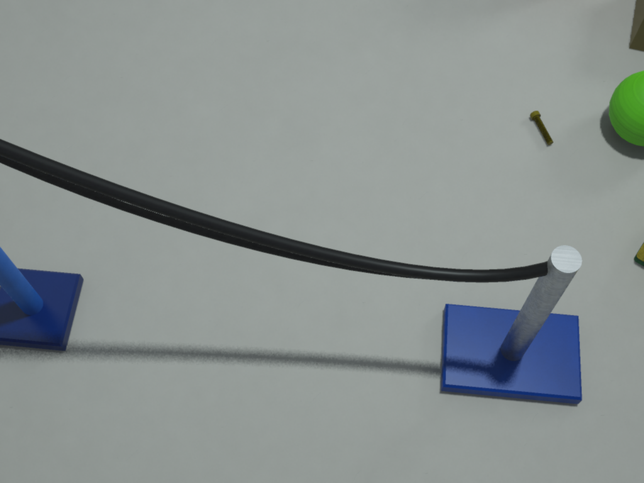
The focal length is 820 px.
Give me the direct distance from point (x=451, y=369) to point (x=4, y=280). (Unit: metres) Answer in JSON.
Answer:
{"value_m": 0.355}
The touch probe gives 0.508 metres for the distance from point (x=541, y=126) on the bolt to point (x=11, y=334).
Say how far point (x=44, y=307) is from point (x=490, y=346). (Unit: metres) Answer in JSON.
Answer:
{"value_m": 0.371}
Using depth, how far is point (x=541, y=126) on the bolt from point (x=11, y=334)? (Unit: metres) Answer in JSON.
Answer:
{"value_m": 0.508}
